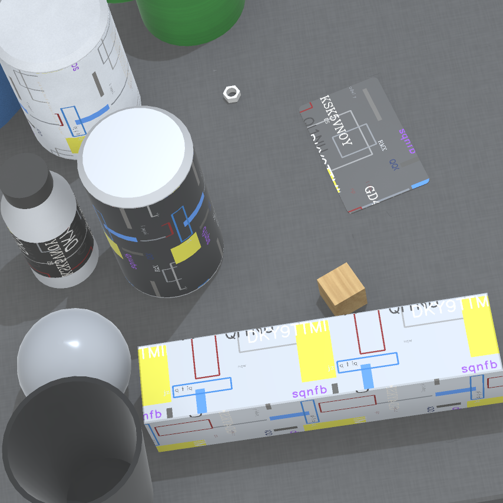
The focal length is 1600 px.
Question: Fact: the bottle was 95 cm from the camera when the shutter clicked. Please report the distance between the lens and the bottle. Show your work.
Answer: Distance ≈ 95.0 cm (your figure)
So the depth is 95.0 cm.
